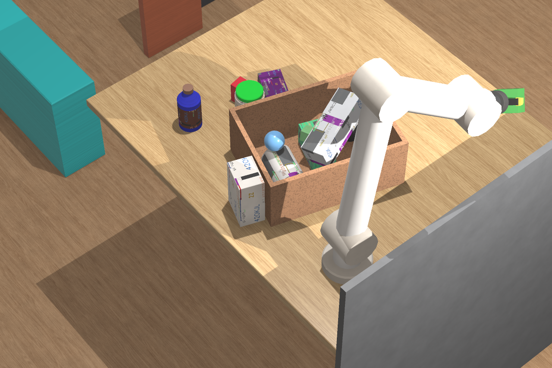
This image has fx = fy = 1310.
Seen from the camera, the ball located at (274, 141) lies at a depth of 3.6 m.
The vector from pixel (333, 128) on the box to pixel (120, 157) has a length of 1.6 m.
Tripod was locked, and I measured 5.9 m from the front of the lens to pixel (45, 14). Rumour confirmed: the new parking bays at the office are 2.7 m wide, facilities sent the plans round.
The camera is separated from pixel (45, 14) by 5.9 m.
